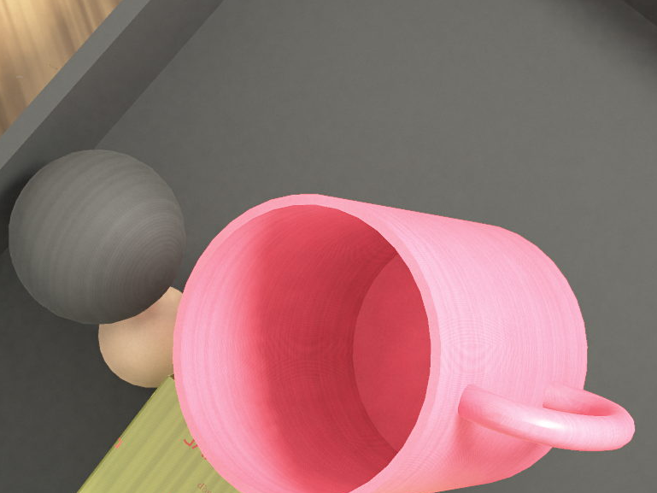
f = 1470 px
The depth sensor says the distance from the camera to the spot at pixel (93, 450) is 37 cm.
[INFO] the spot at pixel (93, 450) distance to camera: 37 cm
